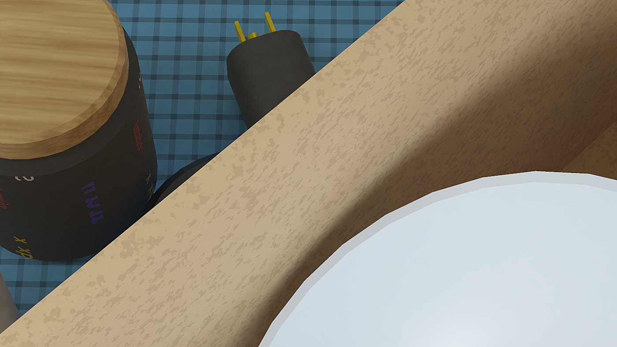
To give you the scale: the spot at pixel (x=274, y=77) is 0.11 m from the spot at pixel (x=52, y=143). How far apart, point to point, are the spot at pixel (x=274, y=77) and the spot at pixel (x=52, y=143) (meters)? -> I get 0.11 m.
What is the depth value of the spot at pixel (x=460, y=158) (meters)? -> The depth is 0.47 m.
